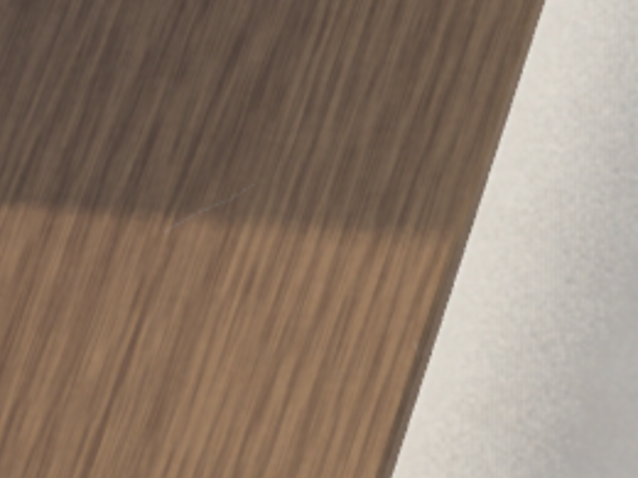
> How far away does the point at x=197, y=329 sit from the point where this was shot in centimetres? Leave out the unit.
109
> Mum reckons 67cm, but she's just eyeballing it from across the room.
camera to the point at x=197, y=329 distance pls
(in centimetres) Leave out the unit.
109
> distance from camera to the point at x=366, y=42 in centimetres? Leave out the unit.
112.8
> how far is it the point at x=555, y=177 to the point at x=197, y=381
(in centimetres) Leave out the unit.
99.3
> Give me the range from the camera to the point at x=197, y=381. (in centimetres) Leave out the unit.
108.3
